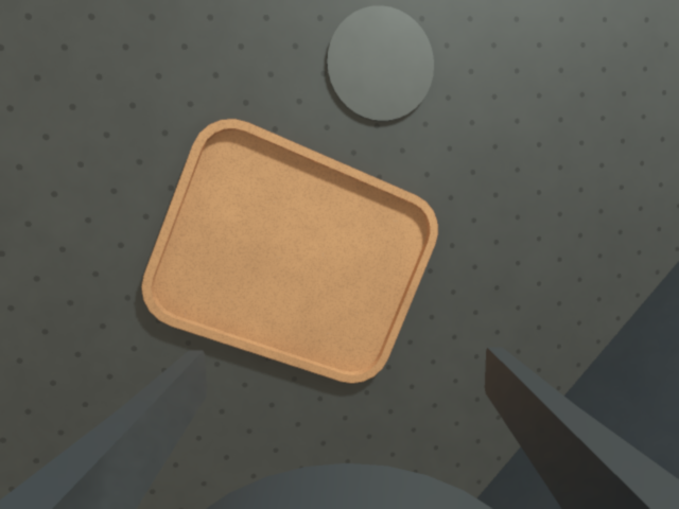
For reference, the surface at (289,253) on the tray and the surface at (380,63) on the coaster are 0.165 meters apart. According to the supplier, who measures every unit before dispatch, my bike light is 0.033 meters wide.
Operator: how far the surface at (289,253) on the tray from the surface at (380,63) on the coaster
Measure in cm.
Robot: 16.5 centimetres.
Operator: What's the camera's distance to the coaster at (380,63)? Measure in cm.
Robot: Approx. 31.9 centimetres.
